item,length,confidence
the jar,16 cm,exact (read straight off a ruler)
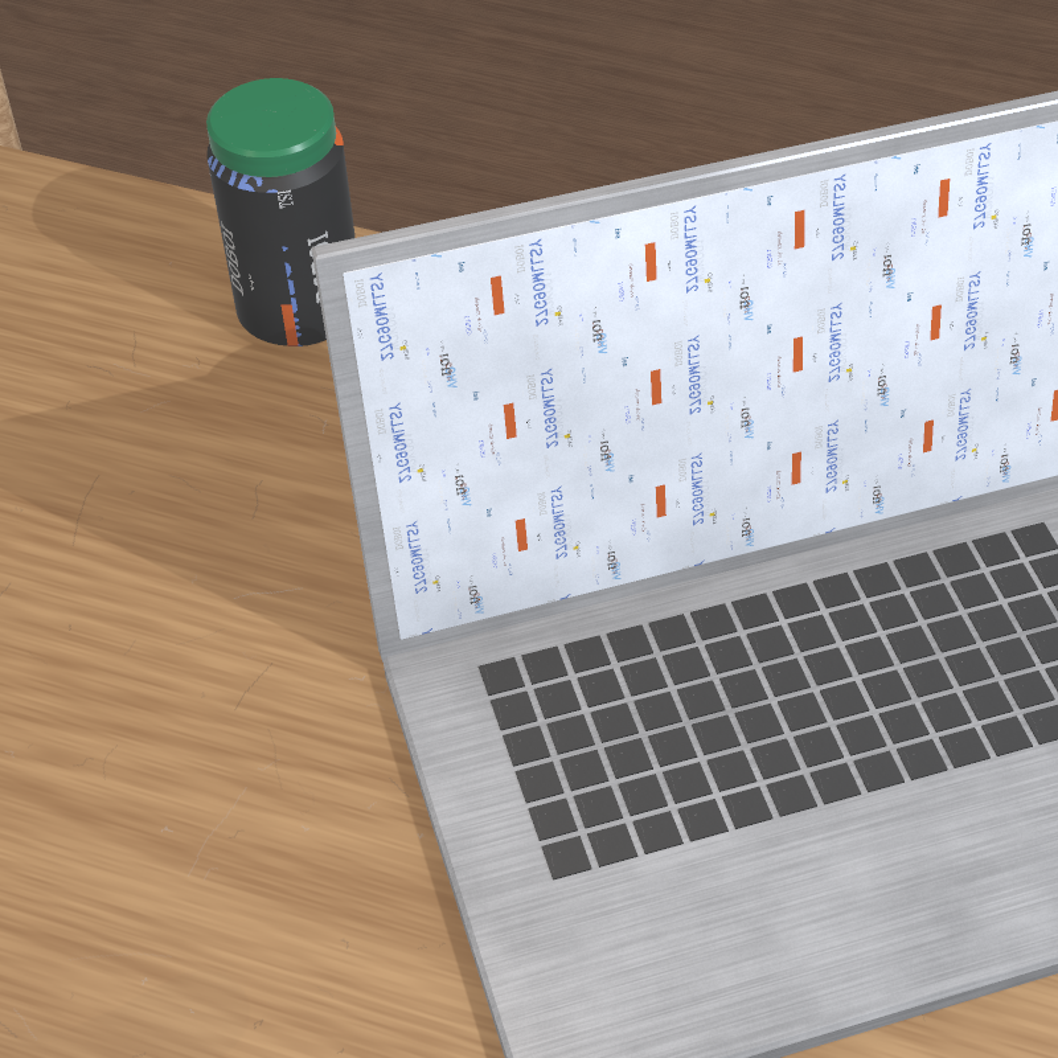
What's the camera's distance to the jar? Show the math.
Physical size ~ 16.0 cm (your figure)
Edges: (265, 80), (303, 346)
Size in the image = sqrt((303 - 265)**2 + (346 - 80)**2) = 269 px
Focal length ~ 2170 px
Distance = focal length * physical size / size in the image = 2170 * 16.0 / 269 = 129.1 cm
